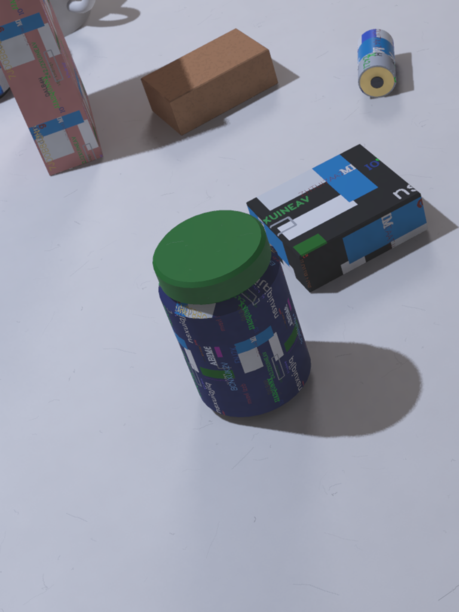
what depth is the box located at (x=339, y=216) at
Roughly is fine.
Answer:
It's about 0.7 m away.
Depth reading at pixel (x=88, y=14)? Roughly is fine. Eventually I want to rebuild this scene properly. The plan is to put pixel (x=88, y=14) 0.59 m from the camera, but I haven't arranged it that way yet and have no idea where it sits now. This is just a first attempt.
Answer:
1.05 m, roughly.
